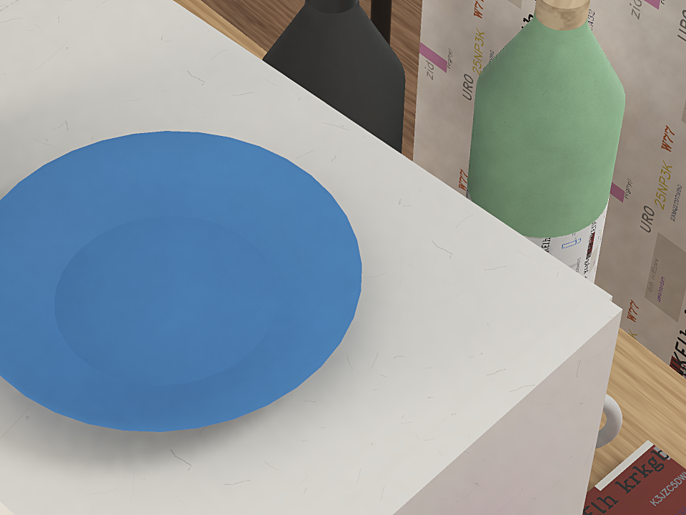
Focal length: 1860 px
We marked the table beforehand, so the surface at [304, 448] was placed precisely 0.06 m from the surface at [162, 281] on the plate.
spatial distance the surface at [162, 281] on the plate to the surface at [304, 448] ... 0.06 m
